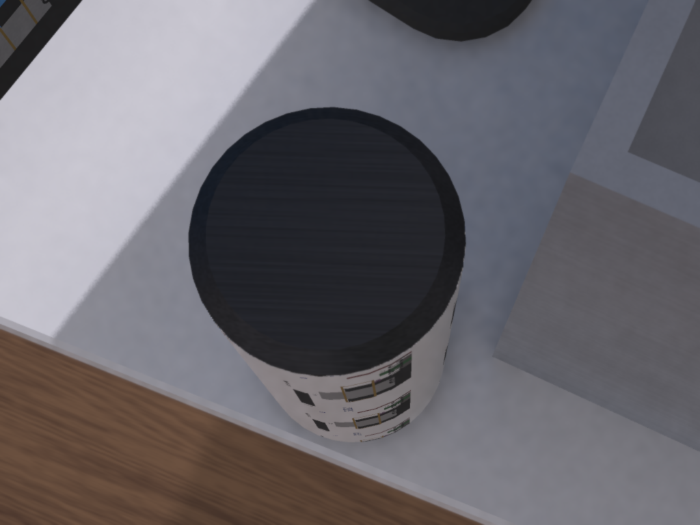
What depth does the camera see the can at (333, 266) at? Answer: Roughly 219 mm from the viewpoint.
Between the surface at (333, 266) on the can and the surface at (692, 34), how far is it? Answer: My estimate is 198 mm.
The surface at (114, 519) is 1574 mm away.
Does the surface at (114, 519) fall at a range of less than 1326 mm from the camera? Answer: no
